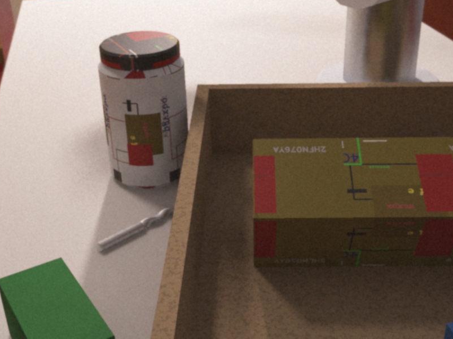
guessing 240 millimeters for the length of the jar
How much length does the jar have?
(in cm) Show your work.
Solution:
Distance from the camera ~ 61.3 cm
Edge pixels: (138, 30), (149, 188)
Size in the image = sqrt((149 - 138)**2 + (188 - 30)**2) = 158 px
Focal length ~ 660 px
True size = distance from the camera * size in the image / focal length = 61.3 * 158 / 660 = 14.7 cm
